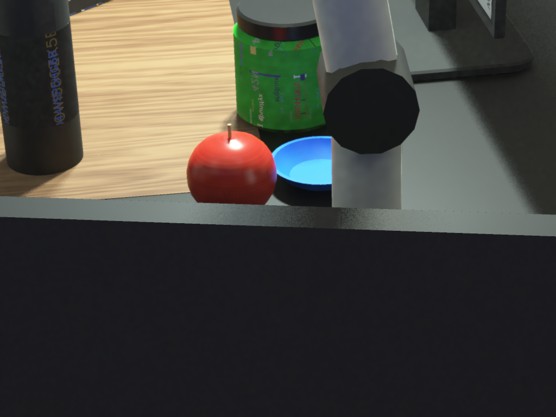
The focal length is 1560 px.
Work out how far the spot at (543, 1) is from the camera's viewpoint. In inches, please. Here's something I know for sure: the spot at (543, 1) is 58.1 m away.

About 58.1 inches, going by the photo. Is 58.1 m a typo?

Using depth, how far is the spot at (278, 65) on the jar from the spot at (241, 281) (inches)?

19.2 inches

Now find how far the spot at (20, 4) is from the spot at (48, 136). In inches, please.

4.3 inches

